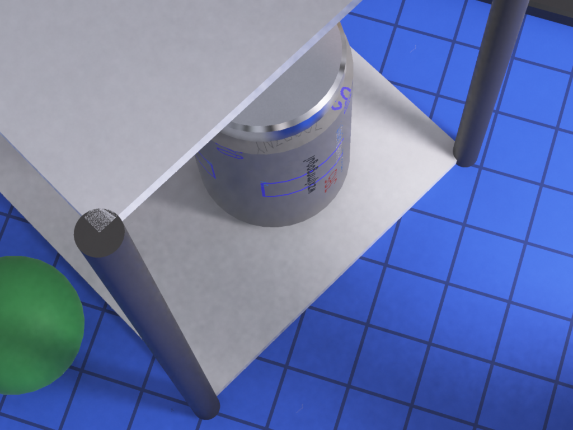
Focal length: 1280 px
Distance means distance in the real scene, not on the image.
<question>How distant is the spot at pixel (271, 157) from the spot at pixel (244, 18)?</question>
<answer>192 millimetres</answer>
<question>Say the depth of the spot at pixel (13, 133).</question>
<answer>349 millimetres</answer>
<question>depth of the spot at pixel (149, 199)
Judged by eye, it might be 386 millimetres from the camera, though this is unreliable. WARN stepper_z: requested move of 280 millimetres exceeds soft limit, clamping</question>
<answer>660 millimetres</answer>
